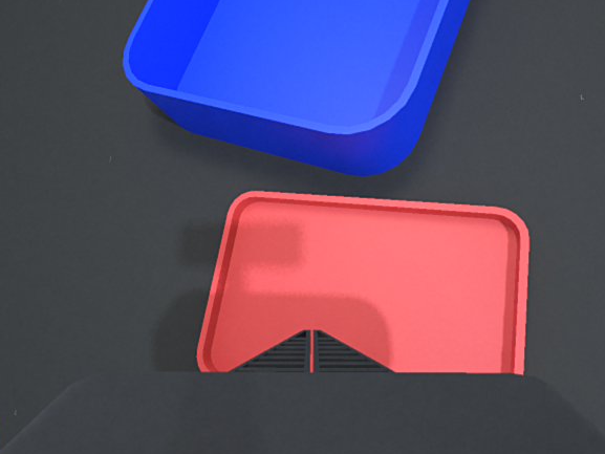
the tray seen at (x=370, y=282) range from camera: 0.229 metres
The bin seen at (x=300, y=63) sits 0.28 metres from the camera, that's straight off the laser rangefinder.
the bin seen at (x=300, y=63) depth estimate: 0.28 metres
